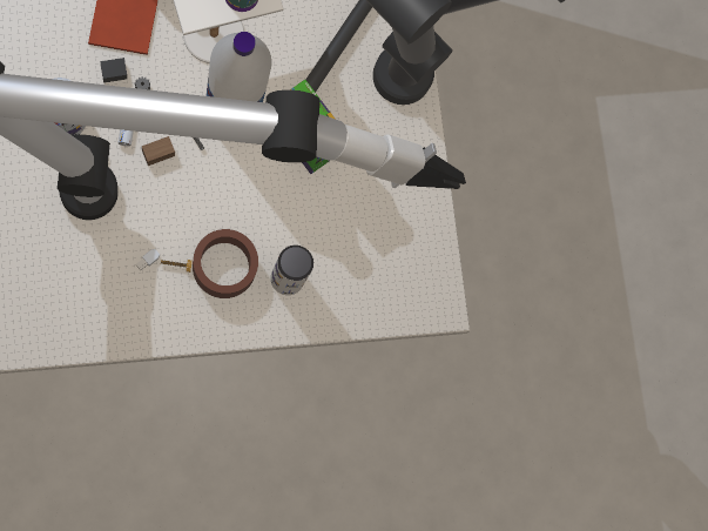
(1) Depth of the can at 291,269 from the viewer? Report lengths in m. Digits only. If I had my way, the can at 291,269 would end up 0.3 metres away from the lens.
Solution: 1.9
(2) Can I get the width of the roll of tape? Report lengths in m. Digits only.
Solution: 0.1
